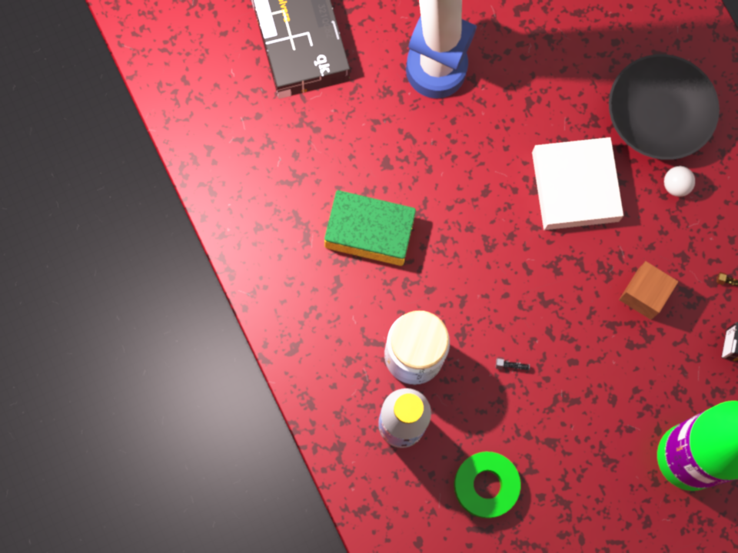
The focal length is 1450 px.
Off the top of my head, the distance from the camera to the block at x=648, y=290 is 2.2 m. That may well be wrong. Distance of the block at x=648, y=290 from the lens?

1.63 m

